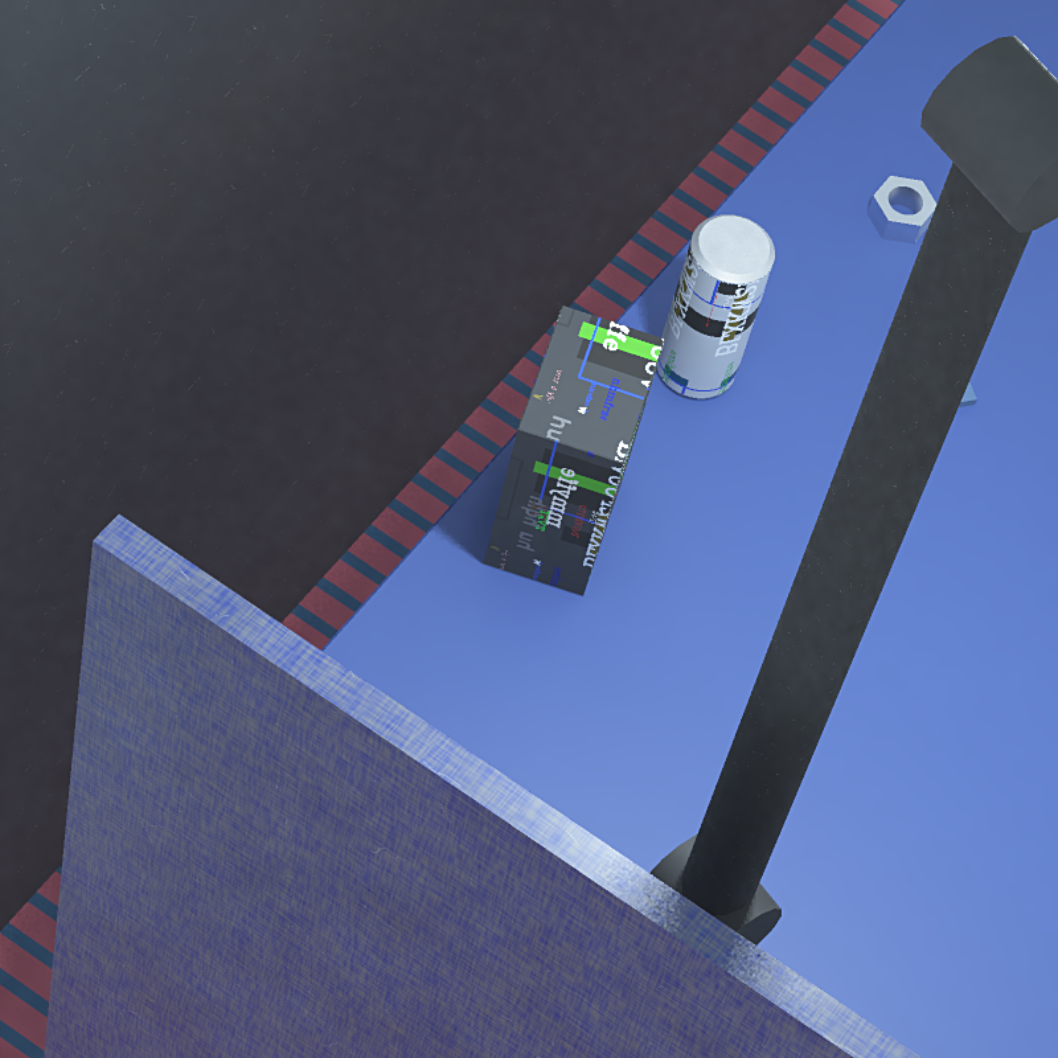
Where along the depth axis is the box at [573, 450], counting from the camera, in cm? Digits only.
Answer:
221
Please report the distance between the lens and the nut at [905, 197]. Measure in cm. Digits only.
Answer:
254
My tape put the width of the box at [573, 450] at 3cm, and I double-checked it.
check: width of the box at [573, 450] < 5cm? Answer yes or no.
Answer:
yes
